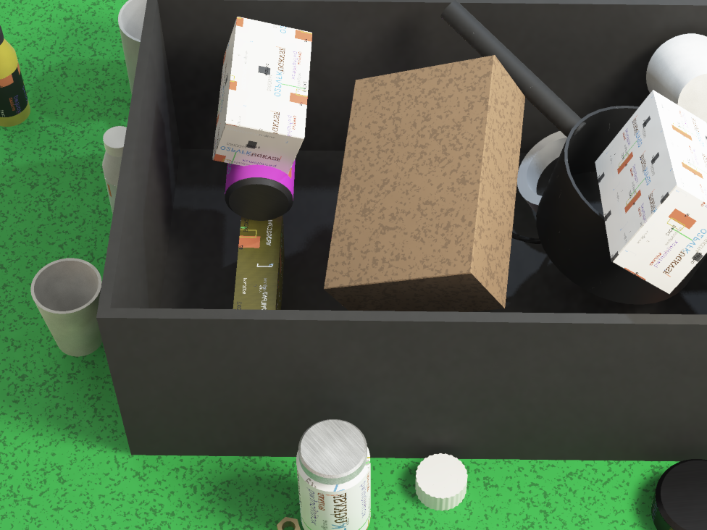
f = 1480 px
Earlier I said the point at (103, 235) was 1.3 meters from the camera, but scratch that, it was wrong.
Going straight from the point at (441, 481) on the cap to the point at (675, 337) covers 0.3 meters.
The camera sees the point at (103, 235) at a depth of 1.6 meters.
